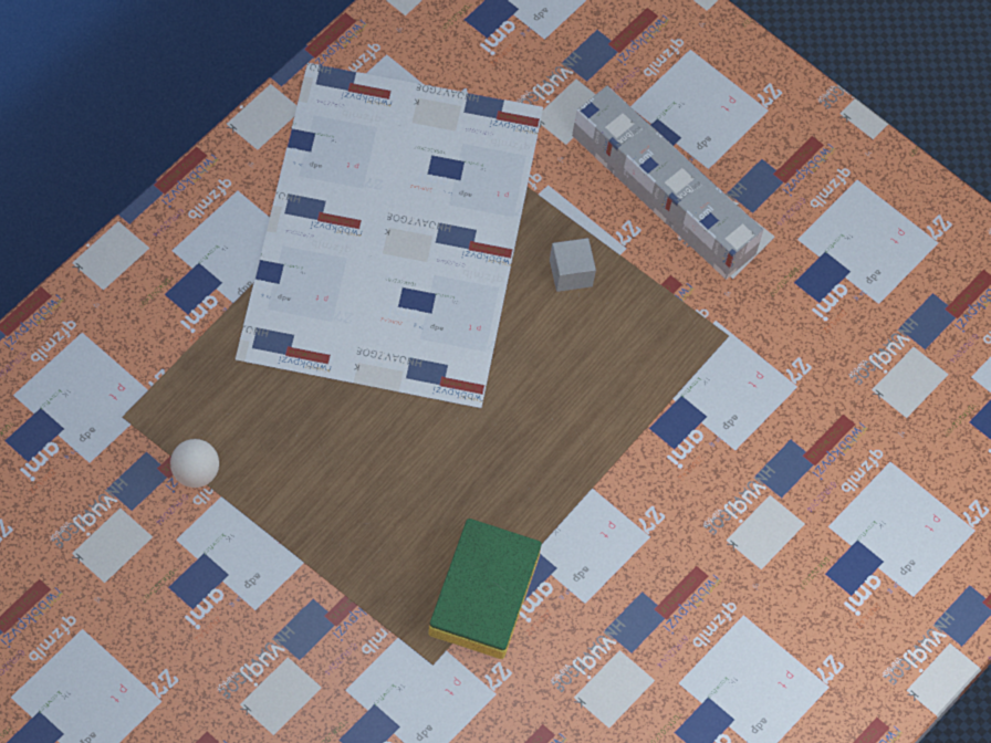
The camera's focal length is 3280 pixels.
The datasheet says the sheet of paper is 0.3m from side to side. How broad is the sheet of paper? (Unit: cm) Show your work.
True size ~ 30.0 cm (from the question)
So the width is 30.0 cm.
